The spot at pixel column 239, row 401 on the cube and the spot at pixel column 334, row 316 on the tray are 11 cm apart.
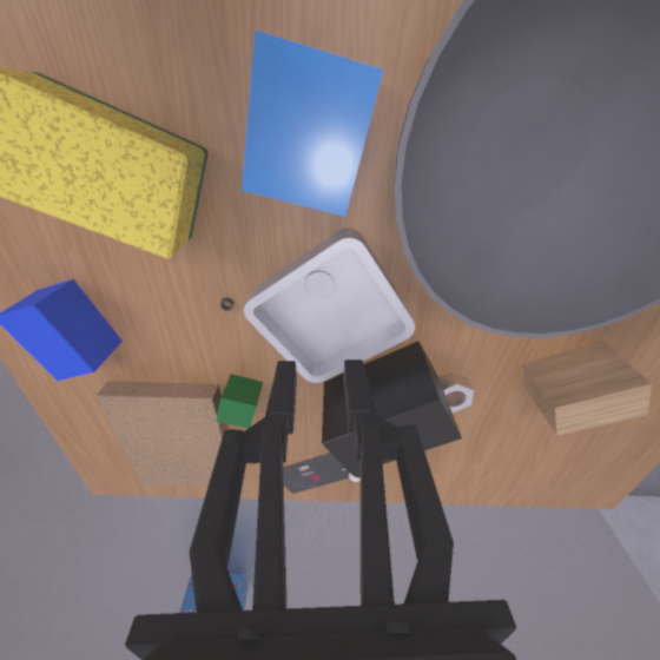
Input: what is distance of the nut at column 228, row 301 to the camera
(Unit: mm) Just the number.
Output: 259
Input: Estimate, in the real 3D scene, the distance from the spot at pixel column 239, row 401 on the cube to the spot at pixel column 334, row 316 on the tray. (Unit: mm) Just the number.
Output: 110
